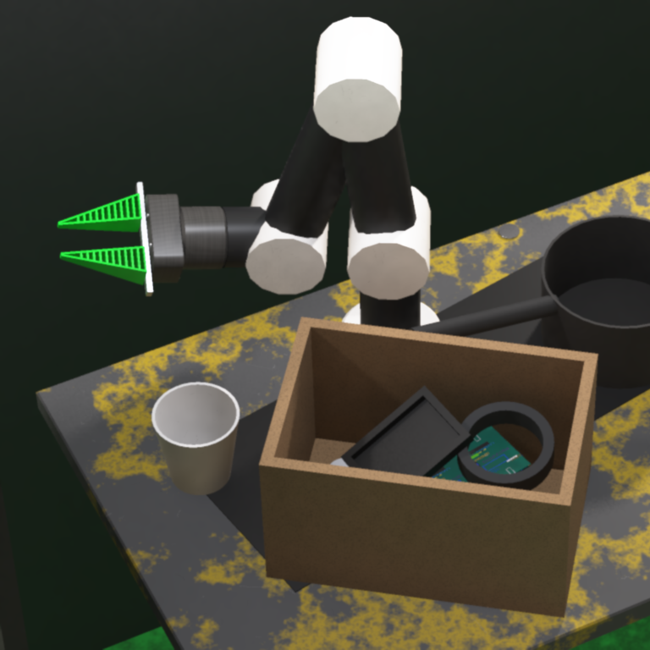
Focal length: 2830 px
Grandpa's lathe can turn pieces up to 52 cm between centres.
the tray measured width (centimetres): 9
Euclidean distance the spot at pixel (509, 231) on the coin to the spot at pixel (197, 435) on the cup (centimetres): 46
